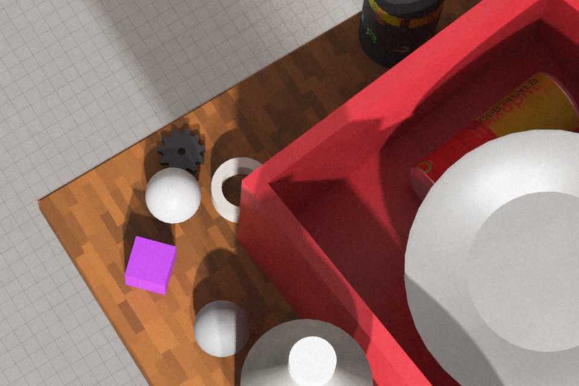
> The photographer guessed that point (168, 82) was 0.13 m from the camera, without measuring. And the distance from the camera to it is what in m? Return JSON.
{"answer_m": 2.88}
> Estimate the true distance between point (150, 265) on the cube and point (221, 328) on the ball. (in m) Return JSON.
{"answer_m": 0.07}
